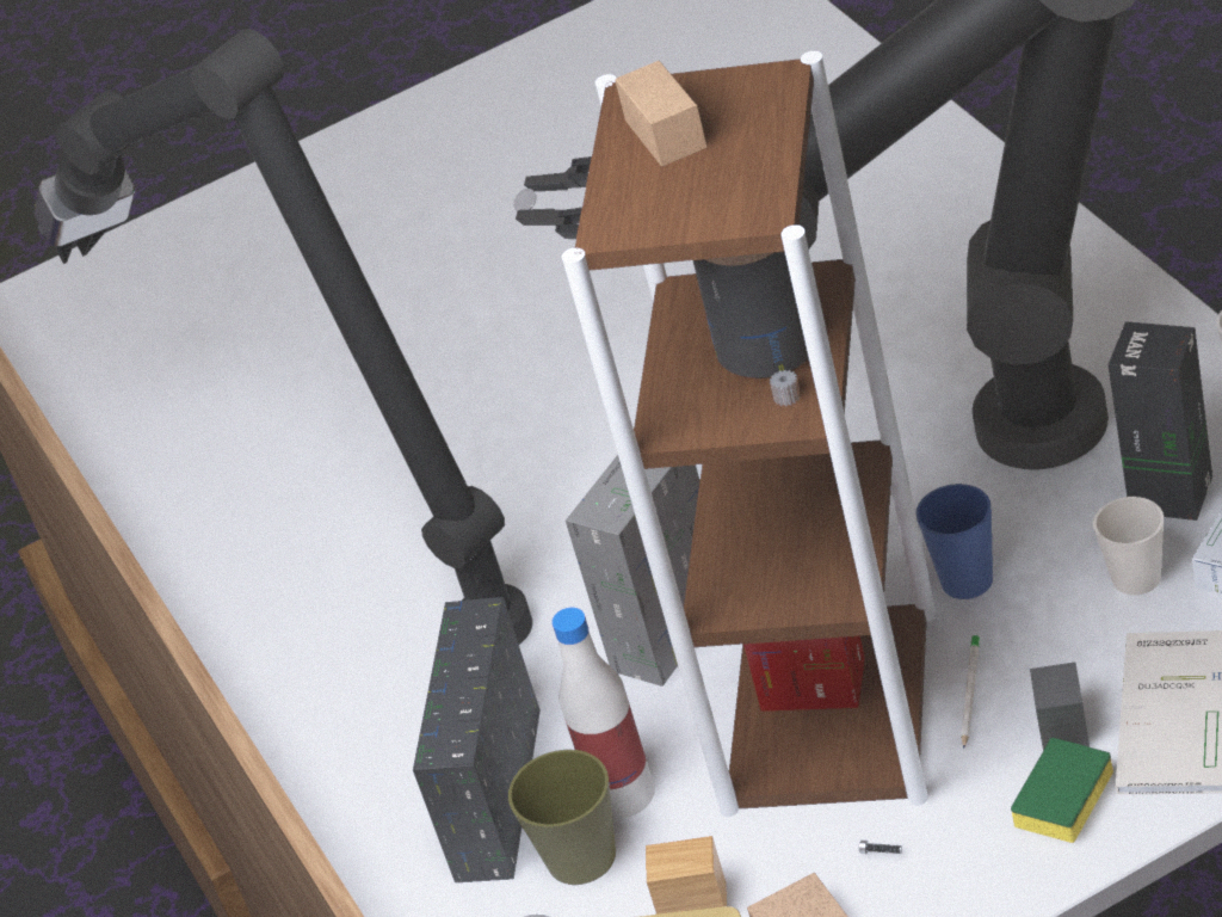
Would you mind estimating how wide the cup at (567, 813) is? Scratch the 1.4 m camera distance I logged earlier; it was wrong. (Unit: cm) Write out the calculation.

Distance ~ 277.3 cm
Edge pixels: (519, 822), (612, 813)
Apparent size = sqrt((612 - 519)**2 + (822 - 813)**2) = 93 px
Focal length ~ 3130 px
Physical size = distance * apparent size / focal length = 277.3 * 93 / 3130 = 8.2 cm
